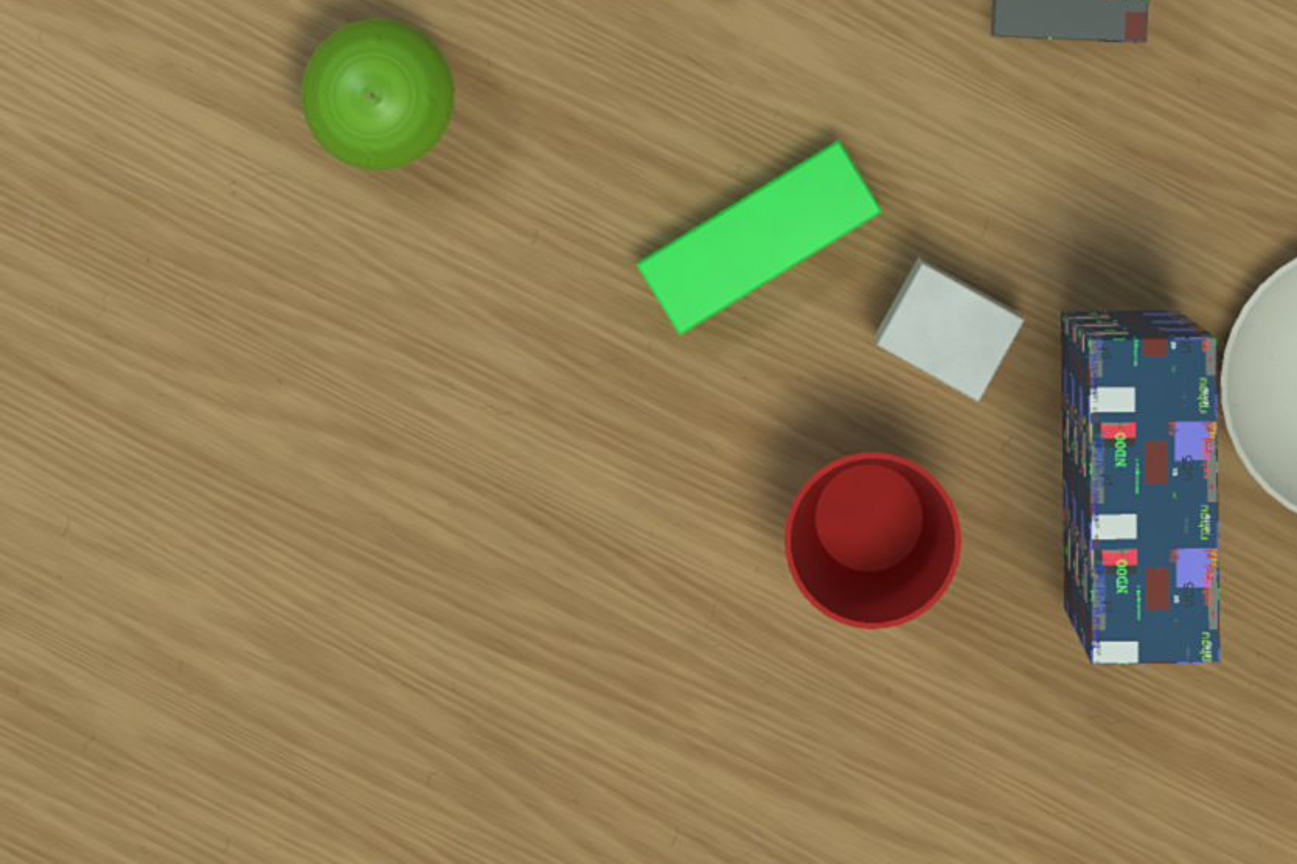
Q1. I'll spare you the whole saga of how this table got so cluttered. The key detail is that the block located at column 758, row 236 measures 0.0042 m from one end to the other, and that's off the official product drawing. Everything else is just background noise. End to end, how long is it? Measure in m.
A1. 0.0042 m can't be right. It looks like about 0.12 m.

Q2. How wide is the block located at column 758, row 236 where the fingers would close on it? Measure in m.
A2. 0.04 m

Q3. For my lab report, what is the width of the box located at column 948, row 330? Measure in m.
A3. 0.06 m

